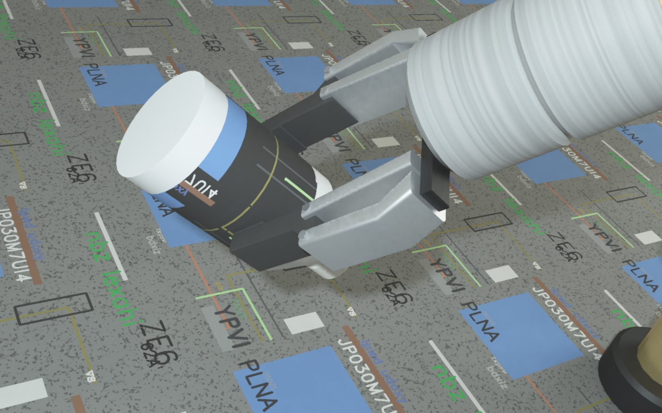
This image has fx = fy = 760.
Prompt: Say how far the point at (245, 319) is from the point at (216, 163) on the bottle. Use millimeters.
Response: 287 millimeters

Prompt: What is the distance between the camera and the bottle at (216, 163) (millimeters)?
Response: 352 millimeters

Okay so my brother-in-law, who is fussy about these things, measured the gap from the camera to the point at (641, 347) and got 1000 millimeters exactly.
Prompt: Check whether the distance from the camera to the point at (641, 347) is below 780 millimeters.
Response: No

